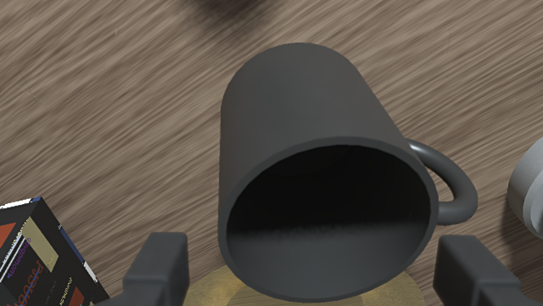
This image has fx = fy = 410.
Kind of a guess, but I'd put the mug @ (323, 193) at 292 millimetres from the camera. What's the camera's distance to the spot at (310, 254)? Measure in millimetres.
189
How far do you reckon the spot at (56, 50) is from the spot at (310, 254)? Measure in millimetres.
151
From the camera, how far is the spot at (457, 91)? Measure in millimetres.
224
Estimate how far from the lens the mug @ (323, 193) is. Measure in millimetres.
223
